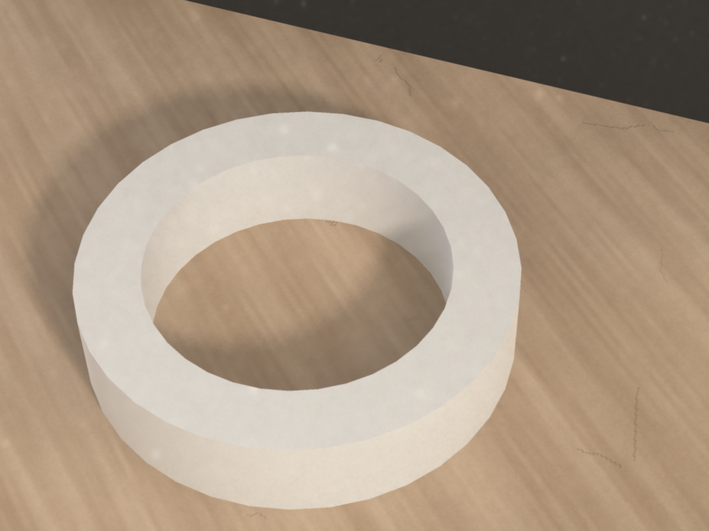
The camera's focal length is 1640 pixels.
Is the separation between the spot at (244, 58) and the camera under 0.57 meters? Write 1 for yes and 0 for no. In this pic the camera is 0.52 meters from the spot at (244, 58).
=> 1
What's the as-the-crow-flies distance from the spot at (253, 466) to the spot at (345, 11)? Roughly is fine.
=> 0.18 meters
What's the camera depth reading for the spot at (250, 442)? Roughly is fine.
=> 0.39 meters
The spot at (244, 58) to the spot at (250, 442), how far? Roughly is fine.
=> 0.17 meters
